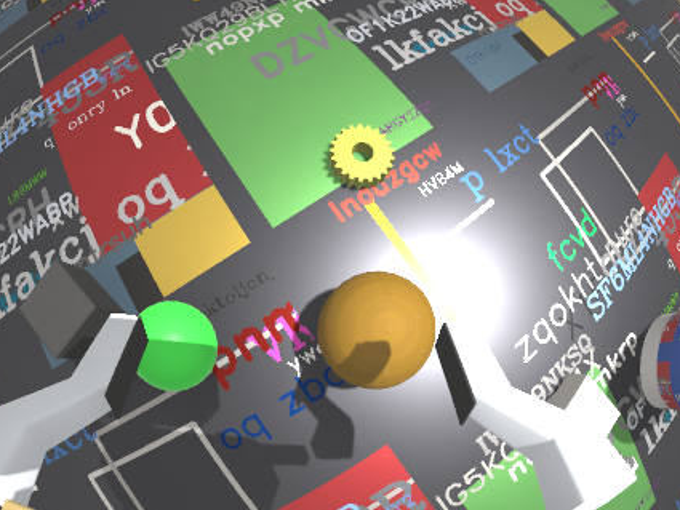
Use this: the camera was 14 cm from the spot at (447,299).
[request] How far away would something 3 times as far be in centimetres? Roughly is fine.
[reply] 42 cm.
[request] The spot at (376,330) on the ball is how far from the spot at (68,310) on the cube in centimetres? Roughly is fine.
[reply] 10 cm.
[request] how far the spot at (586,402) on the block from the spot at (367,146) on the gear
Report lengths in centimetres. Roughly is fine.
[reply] 13 cm.
